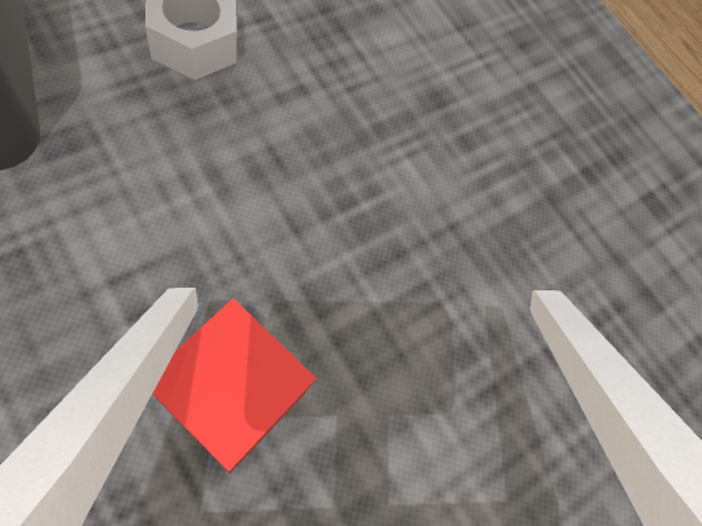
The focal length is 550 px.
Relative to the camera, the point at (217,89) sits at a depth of 21cm.
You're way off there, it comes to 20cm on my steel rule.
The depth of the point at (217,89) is 20cm.
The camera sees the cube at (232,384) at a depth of 13cm.
